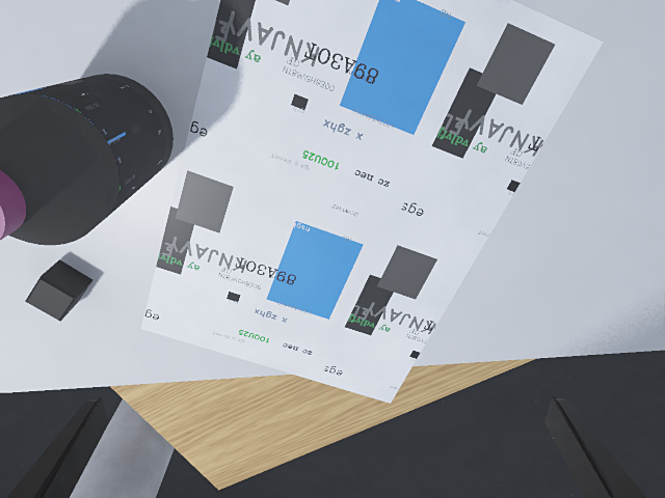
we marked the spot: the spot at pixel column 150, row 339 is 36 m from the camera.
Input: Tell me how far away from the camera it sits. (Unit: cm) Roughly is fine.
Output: Roughly 36 centimetres. The 36 m figure must have the wrong number or unit.
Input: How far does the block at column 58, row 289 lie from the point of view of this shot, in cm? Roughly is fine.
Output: I'd estimate 31 centimetres.
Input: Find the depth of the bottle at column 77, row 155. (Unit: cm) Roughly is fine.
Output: 20 centimetres.
